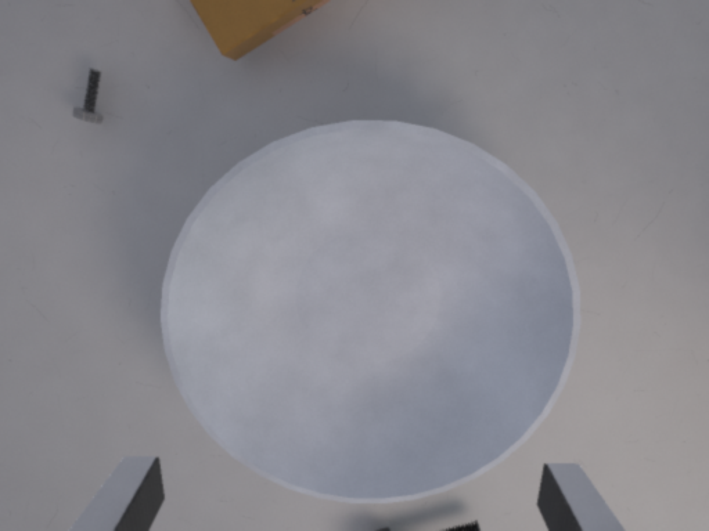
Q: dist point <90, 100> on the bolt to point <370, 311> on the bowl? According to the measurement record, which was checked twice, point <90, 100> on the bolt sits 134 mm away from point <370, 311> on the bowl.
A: 134 mm
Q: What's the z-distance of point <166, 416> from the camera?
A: roughly 223 mm
